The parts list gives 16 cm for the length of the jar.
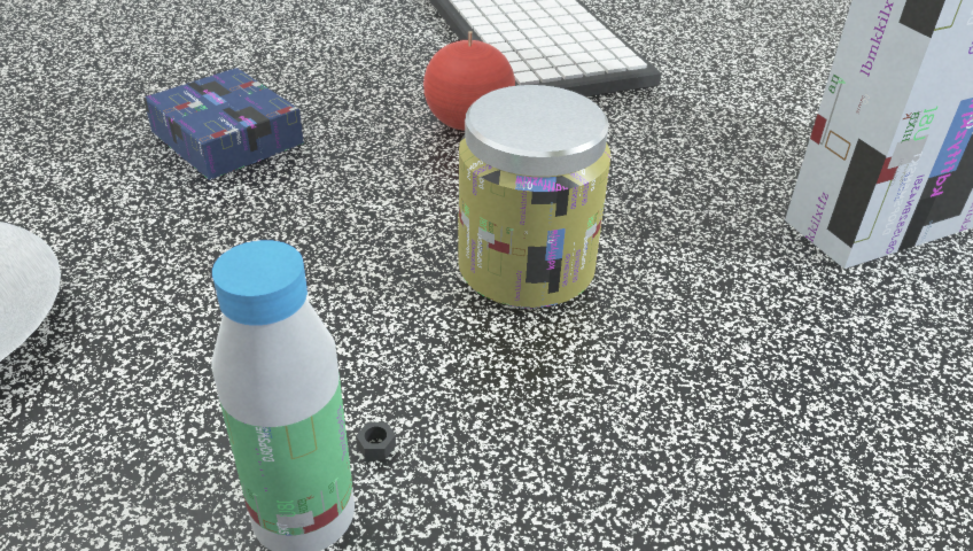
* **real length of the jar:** 16 cm.
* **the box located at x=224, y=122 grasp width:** 12 cm.
